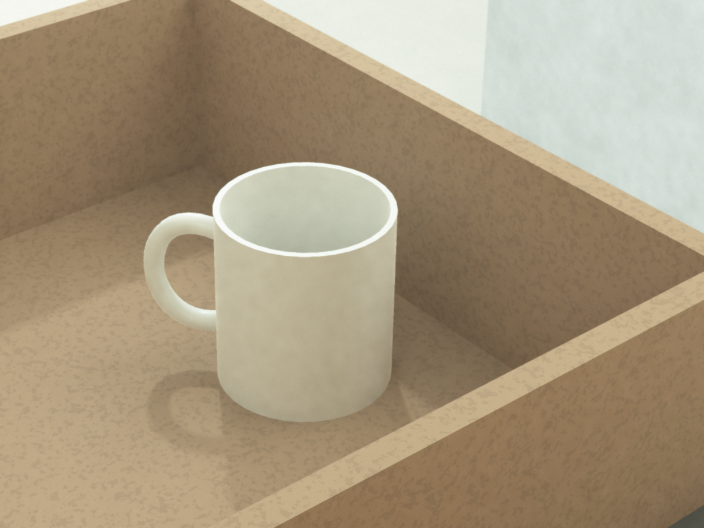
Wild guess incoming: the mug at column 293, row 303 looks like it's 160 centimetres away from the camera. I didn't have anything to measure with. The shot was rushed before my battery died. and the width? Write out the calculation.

Depth ≈ 82.5 cm
Endpoints: (148, 286), (393, 295)
Size in the image = sqrt((393 - 148)^2 + (295 - 286)^2) = 245 px
Focal length ≈ 1740 px
Physical size = depth * size in the image / focal length = 82.5 * 245 / 1740 = 11.6 cm
